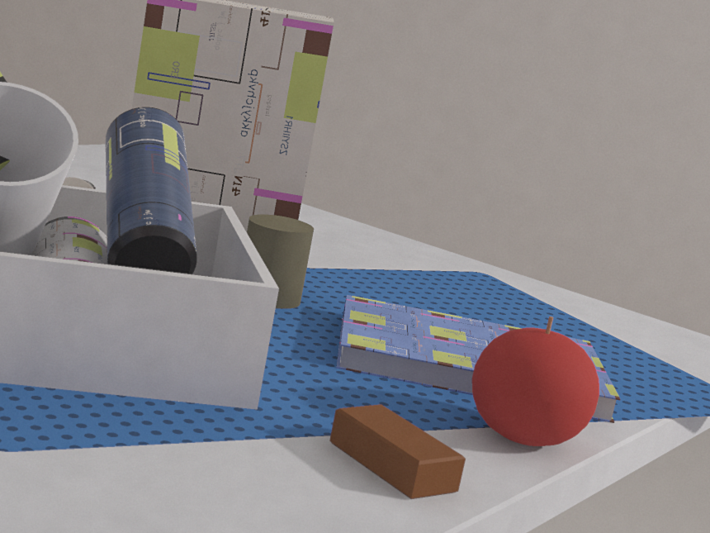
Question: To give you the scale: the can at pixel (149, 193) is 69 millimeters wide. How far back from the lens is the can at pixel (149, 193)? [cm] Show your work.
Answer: Physical size ≈ 6.9 cm (your figure)
Endpoints: (106, 191), (189, 190)
Size in the image = sqrt((189 - 106)^2 + (191 - 190)^2) = 83 px
Focal length ≈ 1220 px
Depth = focal length * physical size / size in the image = 1220 * 6.9 / 83 = 101.4 cm
